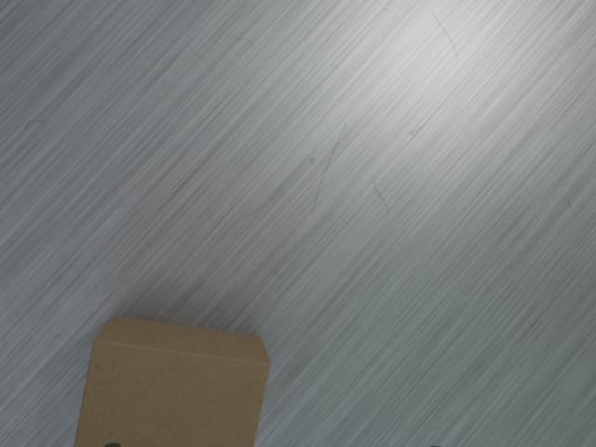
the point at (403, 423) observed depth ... 26 centimetres.
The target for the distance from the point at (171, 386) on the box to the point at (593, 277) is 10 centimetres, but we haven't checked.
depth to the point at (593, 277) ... 27.5 centimetres.
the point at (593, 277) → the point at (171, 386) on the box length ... 23.6 centimetres.
